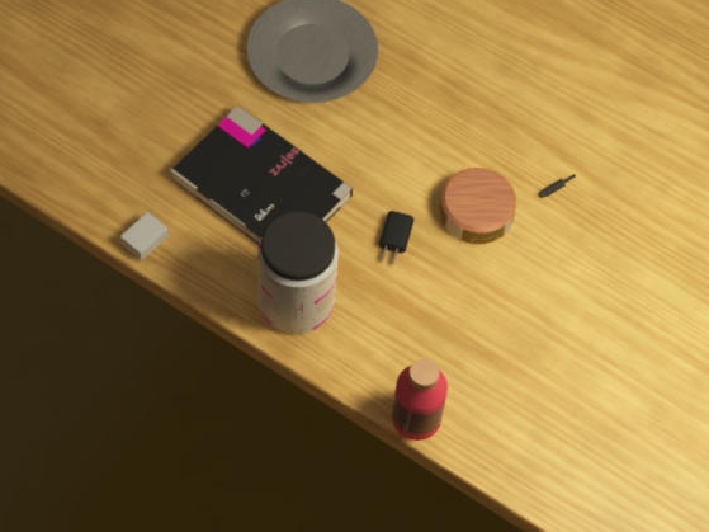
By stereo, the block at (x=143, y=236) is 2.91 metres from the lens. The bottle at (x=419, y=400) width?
0.07 metres.
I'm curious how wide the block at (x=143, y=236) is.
0.07 metres.
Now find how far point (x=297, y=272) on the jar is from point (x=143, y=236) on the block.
0.32 metres.
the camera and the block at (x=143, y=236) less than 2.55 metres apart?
No.
